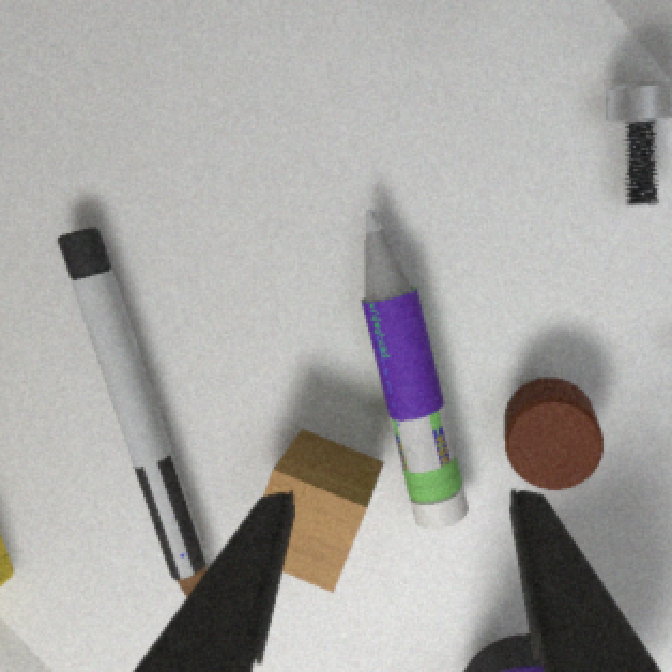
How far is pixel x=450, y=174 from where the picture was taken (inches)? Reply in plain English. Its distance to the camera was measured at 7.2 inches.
7.2 inches from the camera.
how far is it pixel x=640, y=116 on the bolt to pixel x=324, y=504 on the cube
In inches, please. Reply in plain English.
5.1 inches
